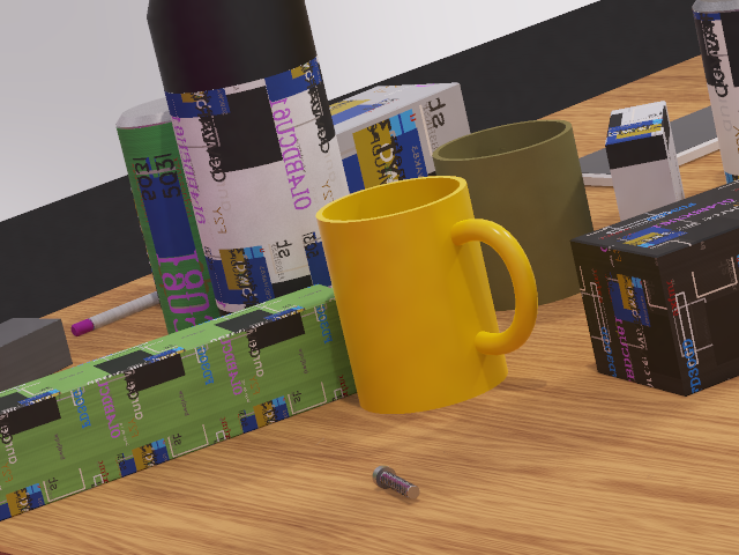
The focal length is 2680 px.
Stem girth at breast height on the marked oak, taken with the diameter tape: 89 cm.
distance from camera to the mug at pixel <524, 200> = 133 cm
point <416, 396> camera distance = 121 cm
